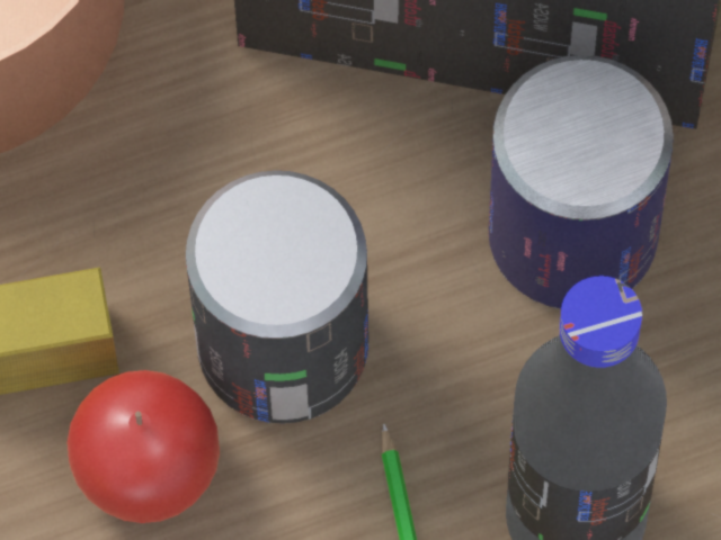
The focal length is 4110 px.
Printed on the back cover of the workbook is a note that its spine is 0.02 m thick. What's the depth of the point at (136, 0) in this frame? The depth is 1.84 m.
